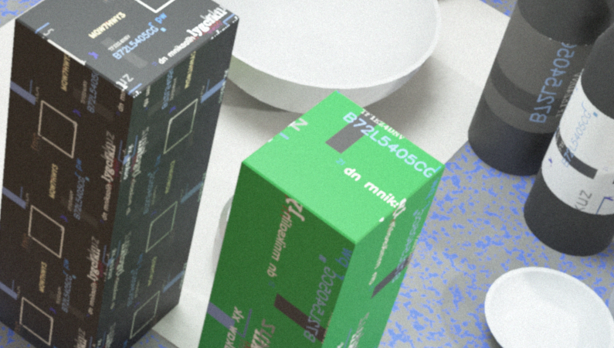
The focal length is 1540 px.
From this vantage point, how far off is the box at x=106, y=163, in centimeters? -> 70.9 cm
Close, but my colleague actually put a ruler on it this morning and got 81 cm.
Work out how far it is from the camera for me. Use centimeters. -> 81 cm
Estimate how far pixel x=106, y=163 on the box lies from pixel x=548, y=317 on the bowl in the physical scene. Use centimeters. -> 37.7 cm
